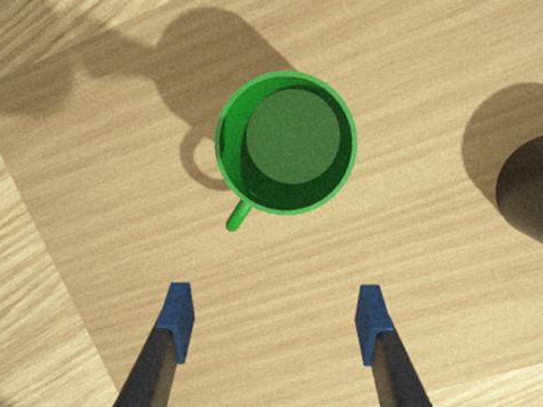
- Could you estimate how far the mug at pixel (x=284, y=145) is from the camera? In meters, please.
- 0.345 m
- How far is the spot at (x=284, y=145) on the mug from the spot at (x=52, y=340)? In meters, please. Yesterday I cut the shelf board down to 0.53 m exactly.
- 0.317 m
